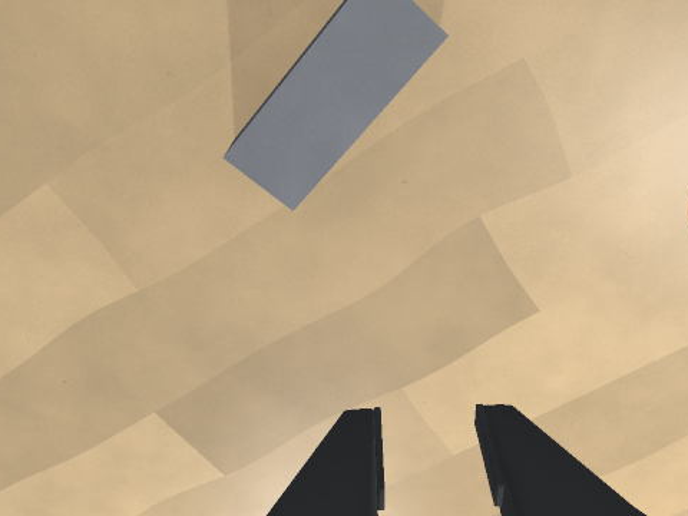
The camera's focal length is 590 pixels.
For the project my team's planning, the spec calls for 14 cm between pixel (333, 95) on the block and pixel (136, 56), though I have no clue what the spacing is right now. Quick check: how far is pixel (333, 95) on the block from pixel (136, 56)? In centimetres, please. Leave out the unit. 6.8
